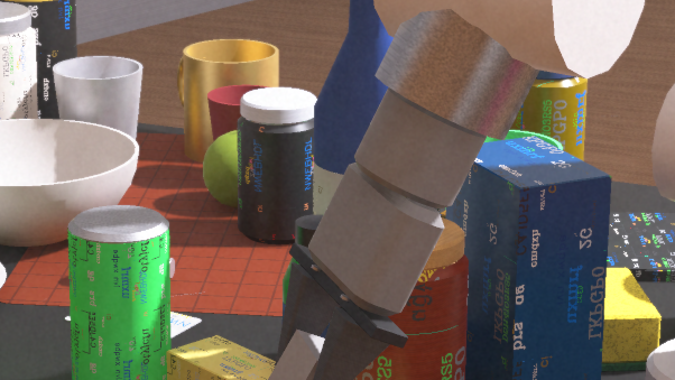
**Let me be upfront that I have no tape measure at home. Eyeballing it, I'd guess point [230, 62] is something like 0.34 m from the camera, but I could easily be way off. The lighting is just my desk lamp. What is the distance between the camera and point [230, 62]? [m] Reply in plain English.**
The depth of point [230, 62] is 1.95 m.

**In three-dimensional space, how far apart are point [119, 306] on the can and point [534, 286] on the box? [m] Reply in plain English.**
In the real scene, point [119, 306] on the can and point [534, 286] on the box are separated by 0.26 m, point to point.

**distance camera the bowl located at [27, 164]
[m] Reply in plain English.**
The distance between the lens and the bowl located at [27, 164] is 1.79 m.

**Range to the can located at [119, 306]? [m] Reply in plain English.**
Measured from the camera, the can located at [119, 306] is 1.37 m away.

